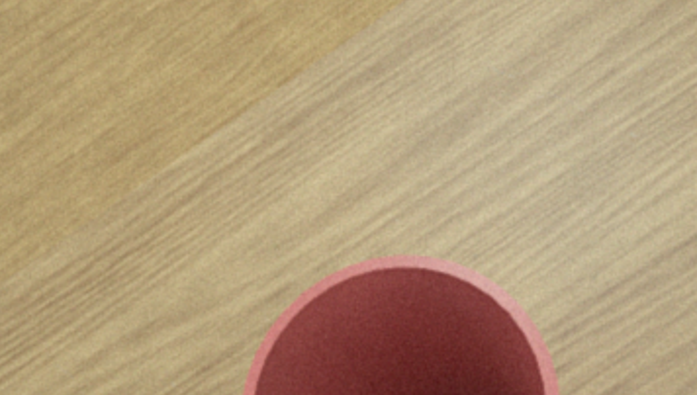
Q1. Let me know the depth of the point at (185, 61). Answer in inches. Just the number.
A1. 66.3

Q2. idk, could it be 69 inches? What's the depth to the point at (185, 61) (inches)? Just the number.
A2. 66.3

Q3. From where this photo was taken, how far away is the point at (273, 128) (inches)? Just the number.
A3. 14.1

